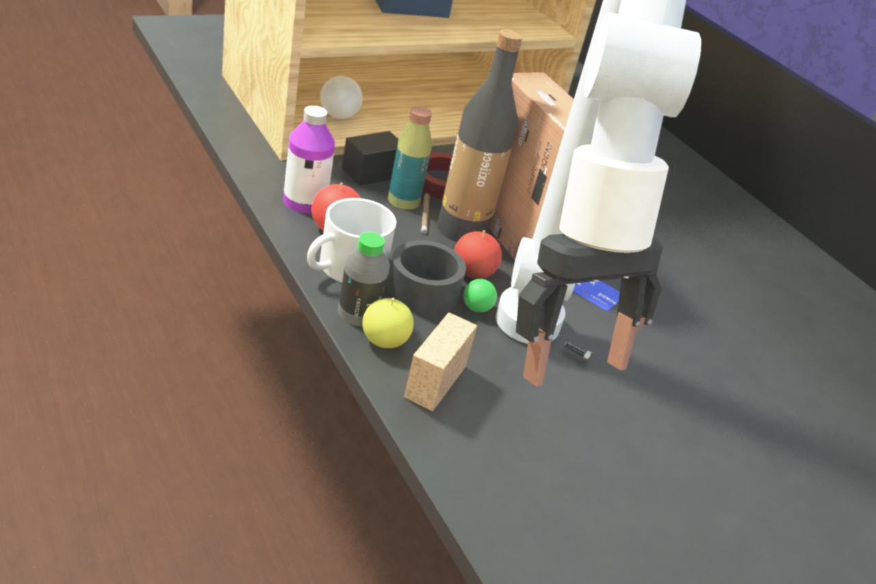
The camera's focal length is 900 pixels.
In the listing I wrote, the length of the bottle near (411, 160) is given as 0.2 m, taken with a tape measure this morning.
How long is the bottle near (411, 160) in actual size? 0.2 m
